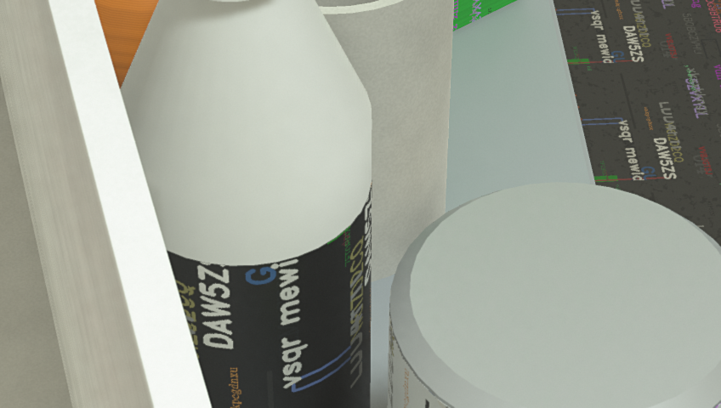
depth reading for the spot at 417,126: 51.2 cm
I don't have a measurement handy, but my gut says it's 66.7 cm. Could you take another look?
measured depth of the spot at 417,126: 51.2 cm
